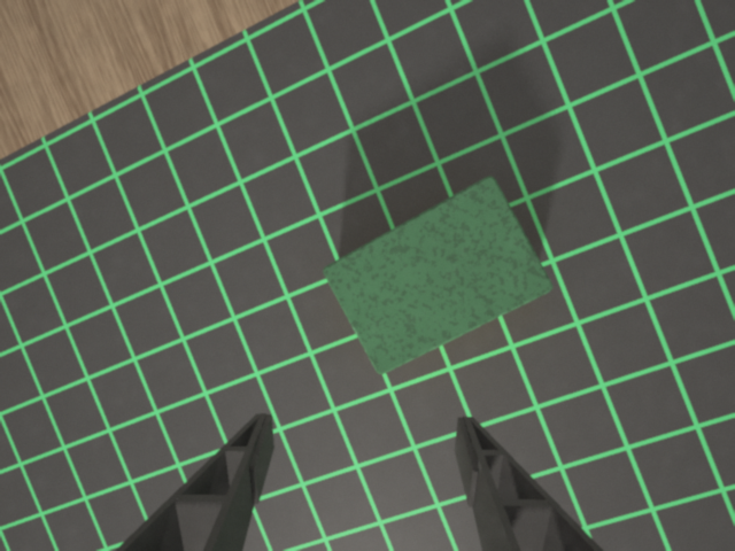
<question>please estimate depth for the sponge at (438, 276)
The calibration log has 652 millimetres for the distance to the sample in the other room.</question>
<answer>about 211 millimetres</answer>
